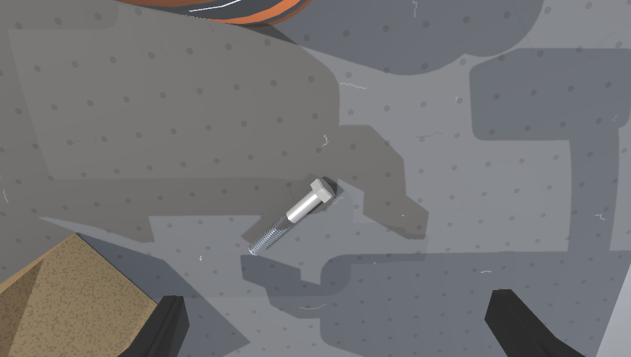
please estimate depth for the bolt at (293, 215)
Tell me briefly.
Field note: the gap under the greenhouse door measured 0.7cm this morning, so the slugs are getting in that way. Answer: 12.7cm from the camera.
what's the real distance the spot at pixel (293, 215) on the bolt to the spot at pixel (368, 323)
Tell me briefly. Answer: Estimated: 7.8cm.
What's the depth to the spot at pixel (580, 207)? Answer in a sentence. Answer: The spot at pixel (580, 207) sits about 13.6cm away.
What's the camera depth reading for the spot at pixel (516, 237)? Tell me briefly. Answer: Roughly 14.2cm.
